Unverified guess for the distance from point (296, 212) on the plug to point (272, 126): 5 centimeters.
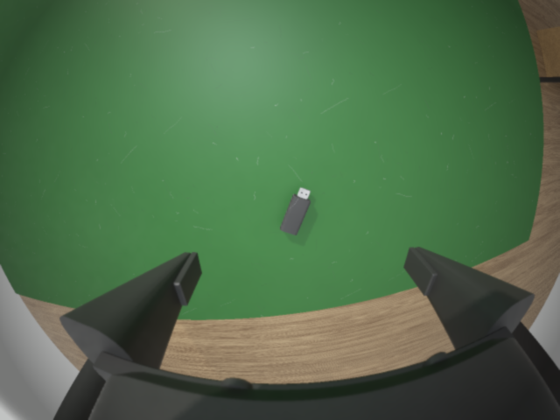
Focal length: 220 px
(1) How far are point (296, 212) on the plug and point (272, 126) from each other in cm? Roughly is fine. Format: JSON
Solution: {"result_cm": 6}
